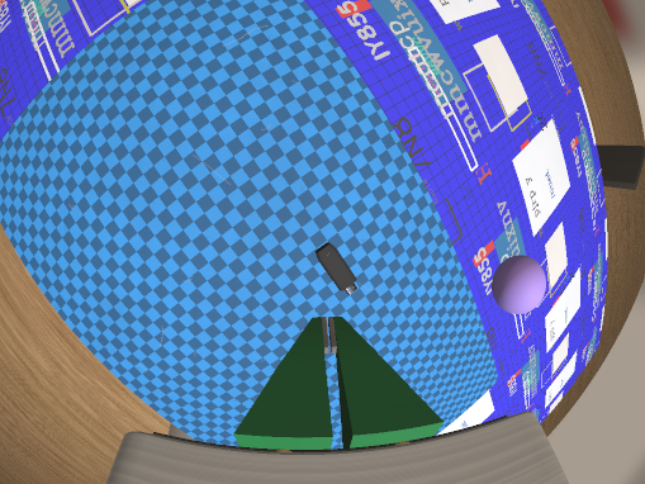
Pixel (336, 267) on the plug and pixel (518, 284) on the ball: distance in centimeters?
about 16.4 centimetres
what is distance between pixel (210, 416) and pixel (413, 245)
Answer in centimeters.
about 22.2 centimetres
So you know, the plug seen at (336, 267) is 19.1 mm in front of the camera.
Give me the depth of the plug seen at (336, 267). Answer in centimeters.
I think there's been a mix-up: it looks like 19.1 centimetres, not 19.1 mm.
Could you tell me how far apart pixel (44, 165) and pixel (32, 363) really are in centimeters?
about 131.9 centimetres
